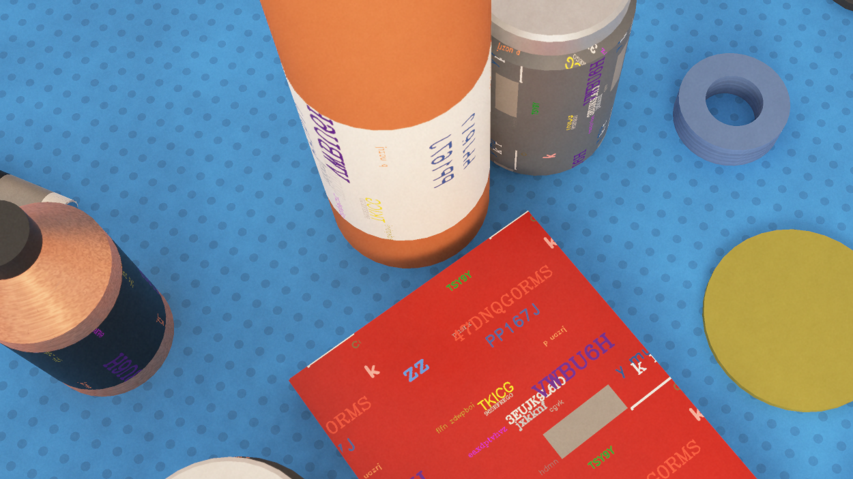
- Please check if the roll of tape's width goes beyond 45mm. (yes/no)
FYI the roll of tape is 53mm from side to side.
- yes
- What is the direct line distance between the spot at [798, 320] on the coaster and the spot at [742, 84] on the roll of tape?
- 122mm
